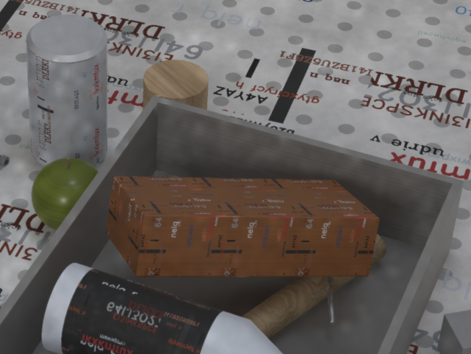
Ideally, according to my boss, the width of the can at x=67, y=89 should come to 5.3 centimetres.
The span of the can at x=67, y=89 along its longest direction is 11.8 centimetres.
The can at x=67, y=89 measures 6.5 centimetres across.
